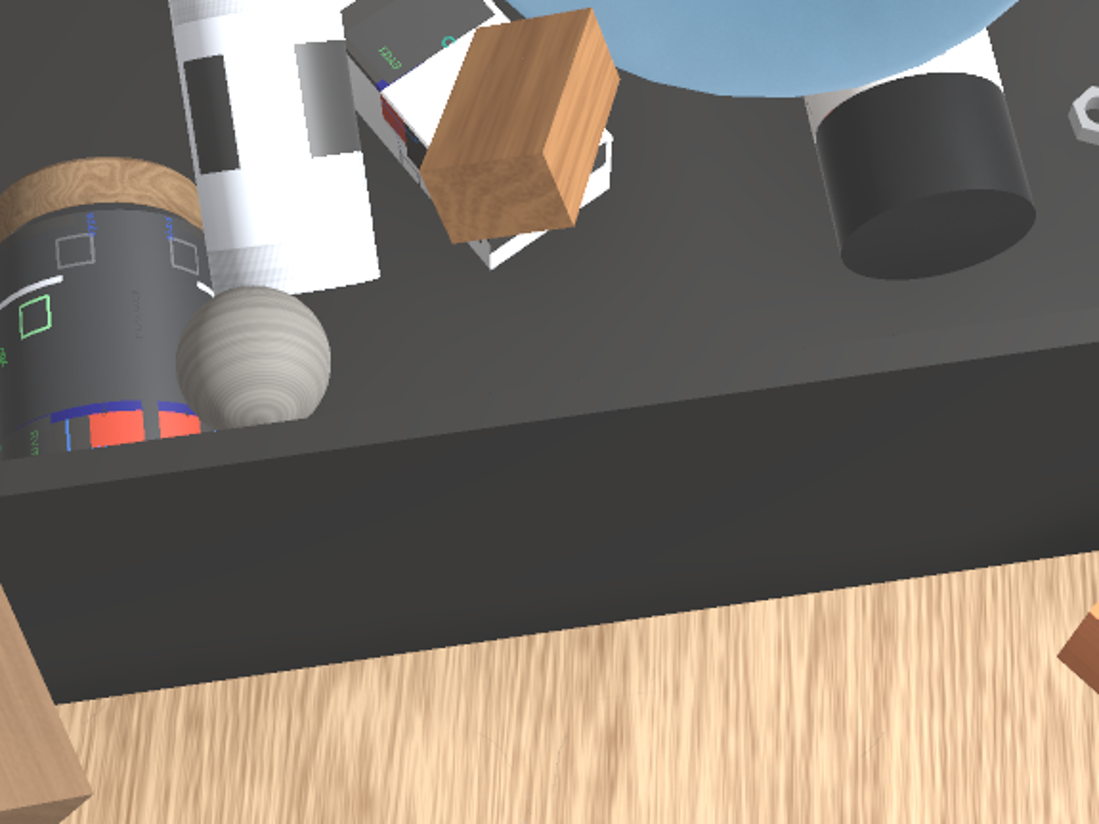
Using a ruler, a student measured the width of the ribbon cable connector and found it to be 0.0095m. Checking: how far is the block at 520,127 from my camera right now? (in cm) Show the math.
Actual size ≈ 4.1 cm
Endpoints: (448, 102), (596, 148)
Size in pixels = √((596 − 448)² + (148 − 102)²) = 155 px
Focal length ≈ 2330 px
Depth = focal length × actual size ÷ size in pixels = 2330 × 4.1 ÷ 155 = 61.6 cm
